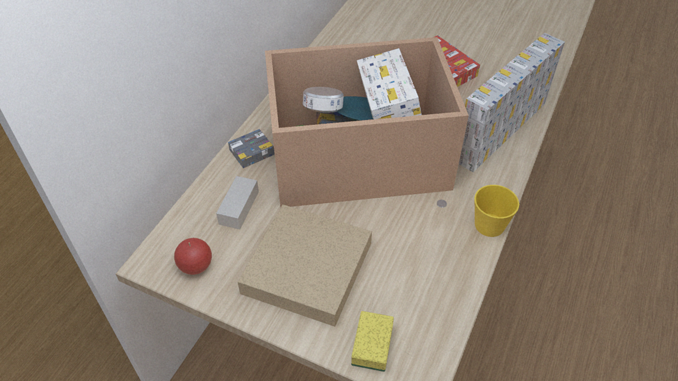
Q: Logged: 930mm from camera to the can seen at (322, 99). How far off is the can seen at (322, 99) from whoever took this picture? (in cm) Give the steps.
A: Distance ≈ 93.0 cm (given)
There's nothing to calculate: the depth is 93.0 cm.
